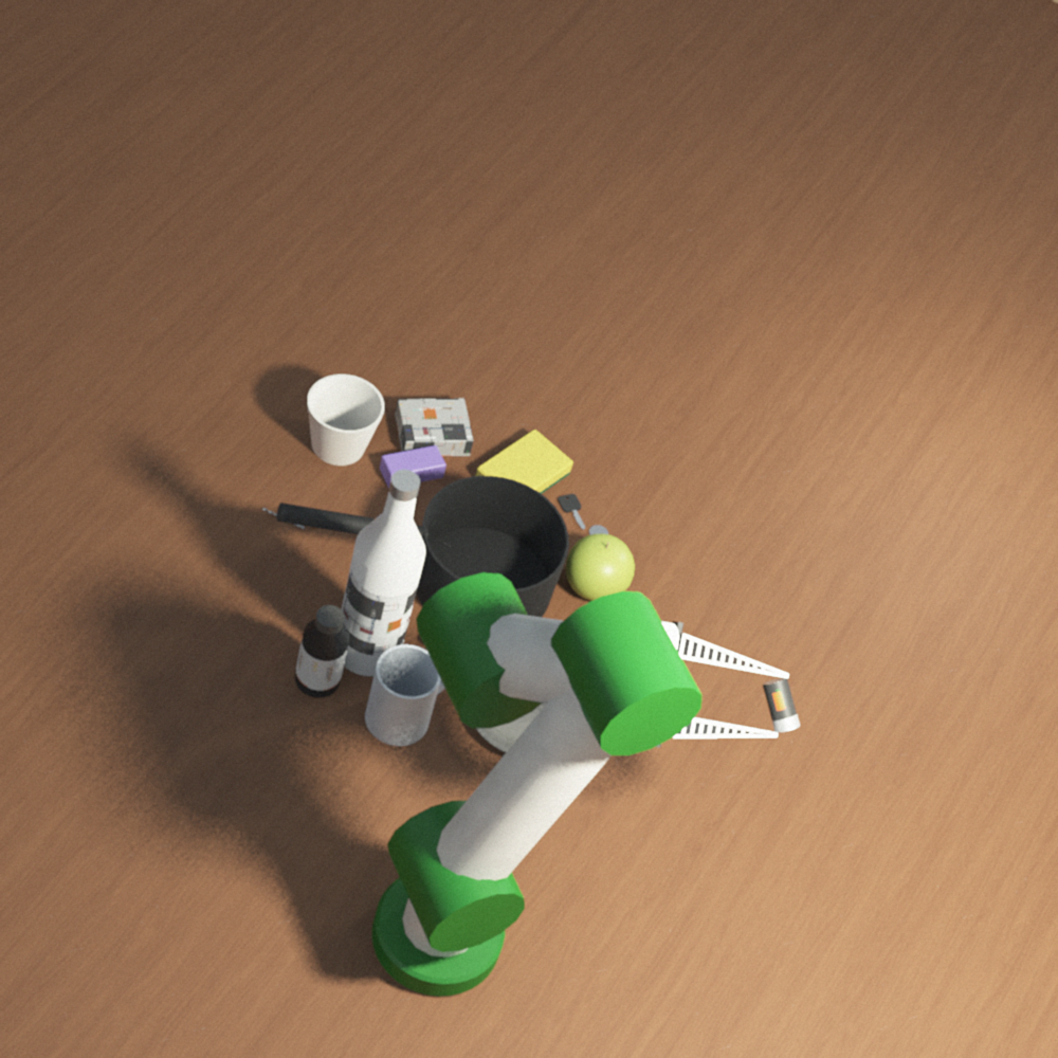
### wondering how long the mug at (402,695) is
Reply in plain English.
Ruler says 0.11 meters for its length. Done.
0.11 meters end to end.

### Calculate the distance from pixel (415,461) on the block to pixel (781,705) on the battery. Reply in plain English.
Straight line: 0.66 meters.

